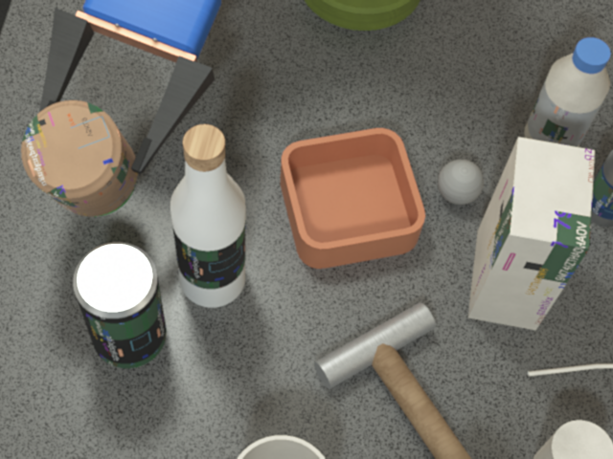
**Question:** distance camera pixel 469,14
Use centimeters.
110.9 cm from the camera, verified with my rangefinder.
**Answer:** Using the given value, 110.9 cm.

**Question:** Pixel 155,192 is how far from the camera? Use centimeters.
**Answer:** It's 98.9 cm away.

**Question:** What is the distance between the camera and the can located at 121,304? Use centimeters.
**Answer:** Depth: 80.3 cm.

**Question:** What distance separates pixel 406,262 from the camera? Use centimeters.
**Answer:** The camera is 96.9 cm from pixel 406,262.

